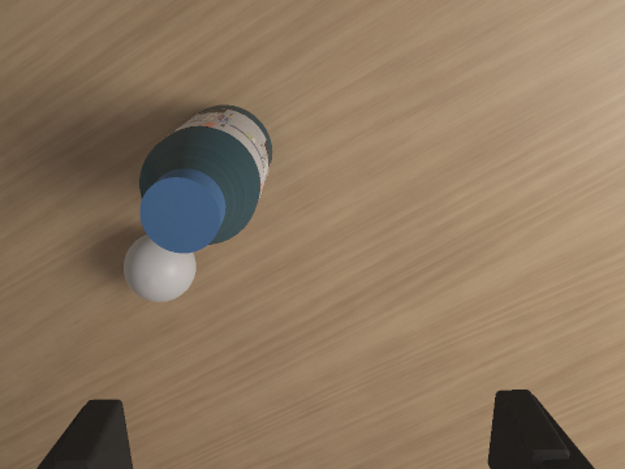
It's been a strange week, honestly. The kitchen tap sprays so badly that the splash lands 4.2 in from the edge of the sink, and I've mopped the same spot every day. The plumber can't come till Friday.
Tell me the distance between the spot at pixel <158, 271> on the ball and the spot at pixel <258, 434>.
6 in.
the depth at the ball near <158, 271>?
11.5 in.
